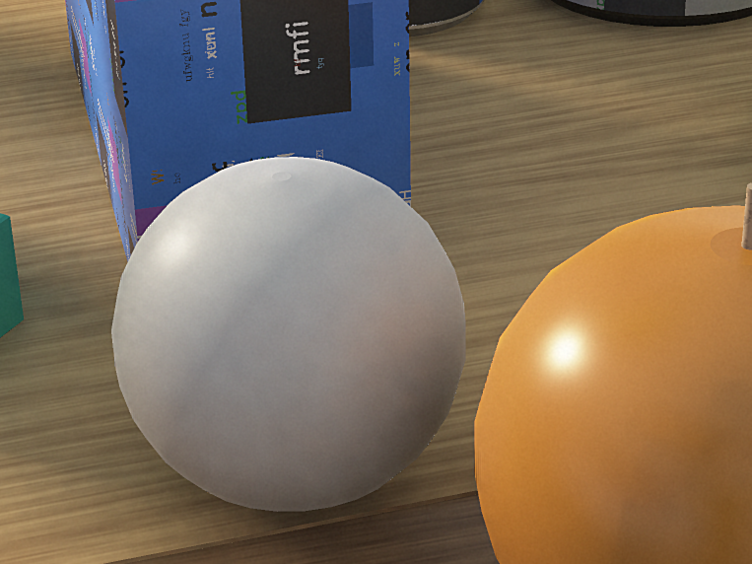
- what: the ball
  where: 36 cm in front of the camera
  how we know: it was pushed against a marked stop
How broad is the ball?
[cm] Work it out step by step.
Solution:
Depth = 36.0 cm (given)
Edge pixels: (111, 334), (465, 334)
Size in pixels = 465 - 111 = 354 px
Focal length ≈ 1980 px
Physical size = depth × size in pixels / focal length = 36.0 × 354 / 1980 = 6.4 cm
